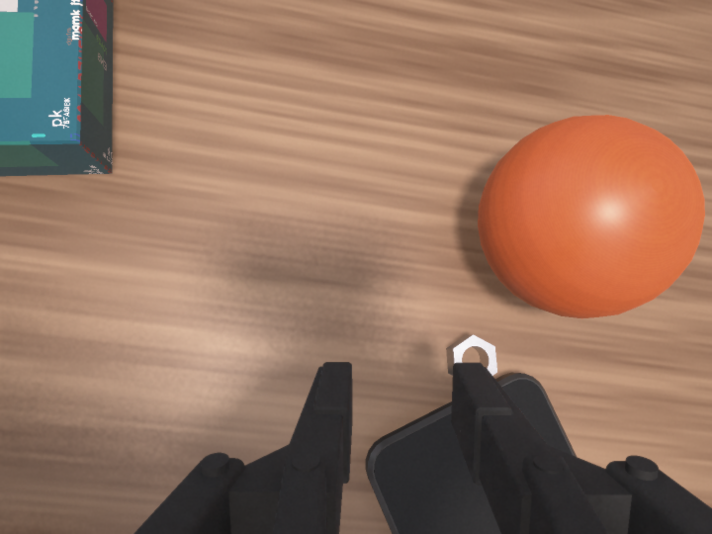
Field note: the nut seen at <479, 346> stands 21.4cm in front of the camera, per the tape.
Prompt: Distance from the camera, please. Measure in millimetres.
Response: 214 mm

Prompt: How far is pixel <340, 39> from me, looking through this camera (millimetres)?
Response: around 243 mm

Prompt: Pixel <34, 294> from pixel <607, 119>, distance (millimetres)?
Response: around 250 mm

